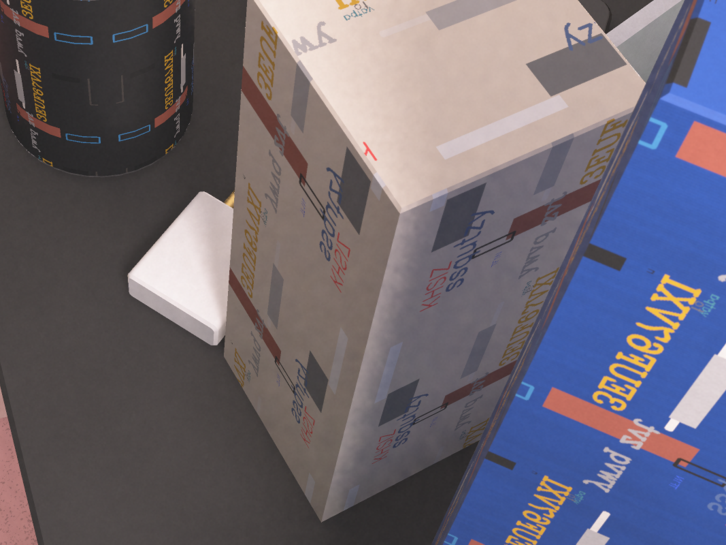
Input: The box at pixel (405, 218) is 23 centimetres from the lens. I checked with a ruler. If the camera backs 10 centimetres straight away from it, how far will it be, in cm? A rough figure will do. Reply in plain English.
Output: It works out to 33 centimetres.
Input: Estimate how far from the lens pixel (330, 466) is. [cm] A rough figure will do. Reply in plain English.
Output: Depth: 32 centimetres.
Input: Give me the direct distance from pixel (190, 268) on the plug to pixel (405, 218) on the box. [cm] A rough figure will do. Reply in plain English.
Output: I get 15 centimetres.
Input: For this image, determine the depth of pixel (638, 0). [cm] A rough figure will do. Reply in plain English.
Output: 46 centimetres from the camera.
